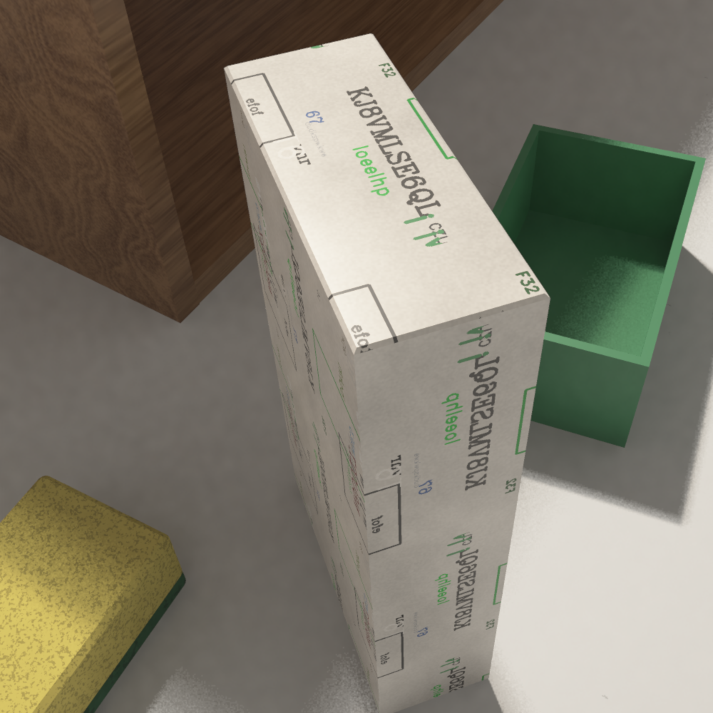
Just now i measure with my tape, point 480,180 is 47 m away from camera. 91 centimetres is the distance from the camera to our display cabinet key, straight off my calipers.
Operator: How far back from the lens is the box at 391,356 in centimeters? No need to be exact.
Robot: 16 centimetres
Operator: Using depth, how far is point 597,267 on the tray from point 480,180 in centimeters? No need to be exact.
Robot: 8 centimetres
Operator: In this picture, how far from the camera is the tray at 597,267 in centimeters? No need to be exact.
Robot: 42 centimetres
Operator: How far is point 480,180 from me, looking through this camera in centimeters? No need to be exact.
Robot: It looks closer to 47 centimetres, so I'd double-check that 47 m.
